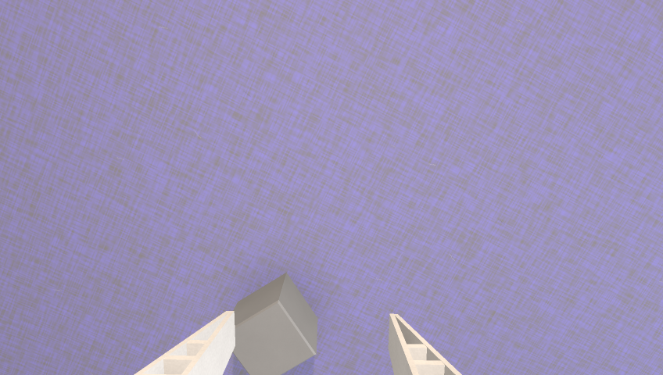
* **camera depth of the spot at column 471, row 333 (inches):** 11
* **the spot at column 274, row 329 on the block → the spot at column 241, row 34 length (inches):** 8
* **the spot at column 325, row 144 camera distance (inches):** 10
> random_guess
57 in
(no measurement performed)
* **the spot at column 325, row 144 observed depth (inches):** 10
